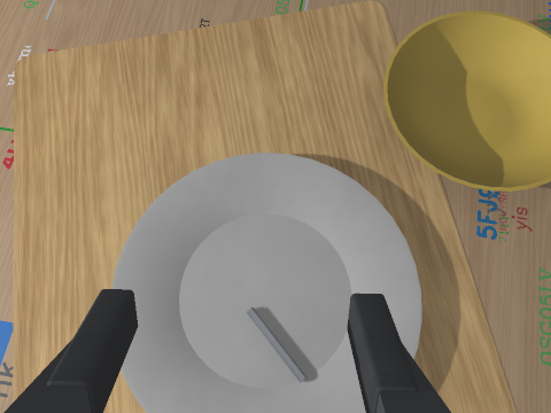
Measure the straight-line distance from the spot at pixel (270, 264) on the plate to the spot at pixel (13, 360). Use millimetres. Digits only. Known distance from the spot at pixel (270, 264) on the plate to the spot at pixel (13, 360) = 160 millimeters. 160
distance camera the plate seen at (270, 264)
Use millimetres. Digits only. 281
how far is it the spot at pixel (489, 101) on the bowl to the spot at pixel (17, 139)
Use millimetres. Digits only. 323
